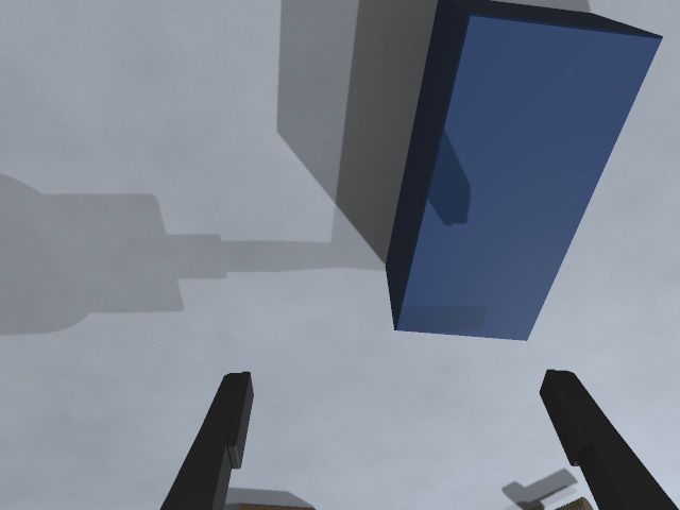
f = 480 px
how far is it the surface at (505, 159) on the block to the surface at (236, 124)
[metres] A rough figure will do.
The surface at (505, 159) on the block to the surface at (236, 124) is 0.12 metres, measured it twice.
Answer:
0.12 metres
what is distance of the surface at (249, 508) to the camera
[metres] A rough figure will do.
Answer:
0.4 metres
